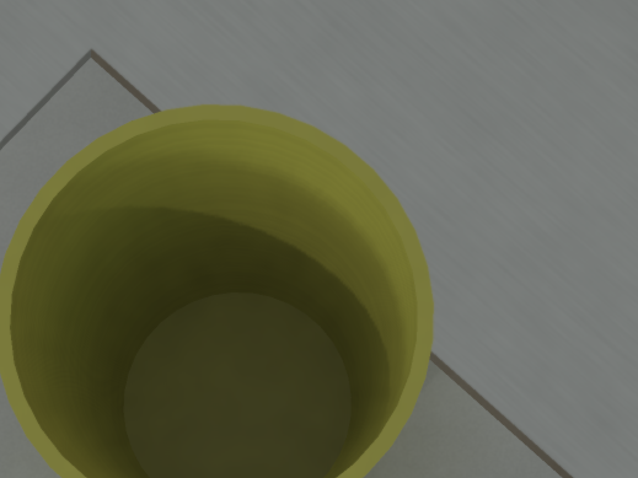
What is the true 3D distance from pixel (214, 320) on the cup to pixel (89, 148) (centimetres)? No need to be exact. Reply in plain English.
They're about 11 cm apart.
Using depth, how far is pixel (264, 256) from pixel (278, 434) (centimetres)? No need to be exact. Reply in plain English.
Around 4 cm, point to point.
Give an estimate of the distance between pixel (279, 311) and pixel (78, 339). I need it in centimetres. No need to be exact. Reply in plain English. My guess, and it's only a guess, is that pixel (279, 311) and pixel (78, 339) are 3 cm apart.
That's roughly 7 cm.
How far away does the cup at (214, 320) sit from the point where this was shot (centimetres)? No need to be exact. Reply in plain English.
That's 58 cm.
